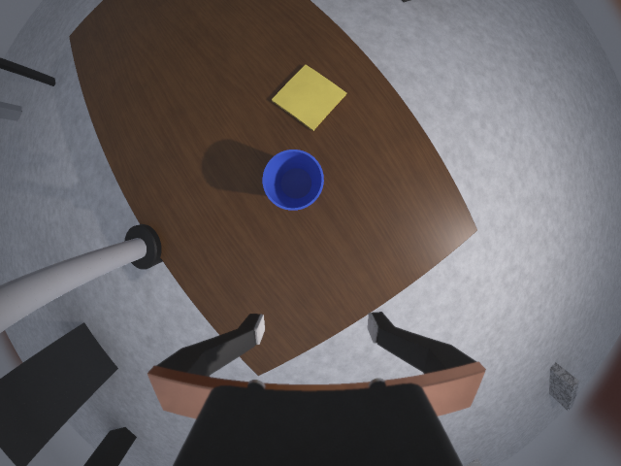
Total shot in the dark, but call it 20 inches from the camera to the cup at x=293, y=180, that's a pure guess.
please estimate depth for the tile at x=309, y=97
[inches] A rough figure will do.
15
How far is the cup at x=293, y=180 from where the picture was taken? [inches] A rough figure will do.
16
